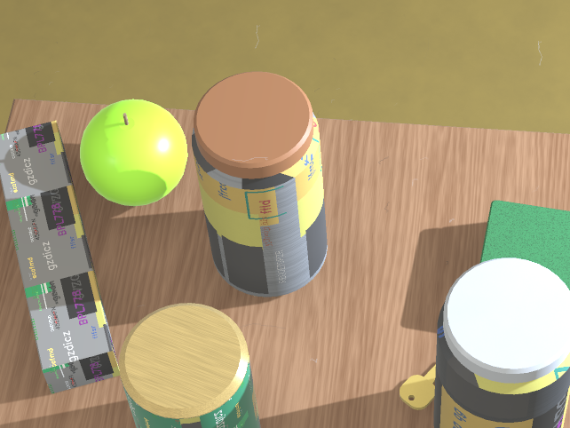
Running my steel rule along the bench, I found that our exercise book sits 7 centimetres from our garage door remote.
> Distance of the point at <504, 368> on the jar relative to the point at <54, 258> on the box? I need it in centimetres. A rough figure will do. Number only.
33
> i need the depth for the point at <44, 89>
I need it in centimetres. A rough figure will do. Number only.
215
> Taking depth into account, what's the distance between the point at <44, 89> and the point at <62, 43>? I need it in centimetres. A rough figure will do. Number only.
8
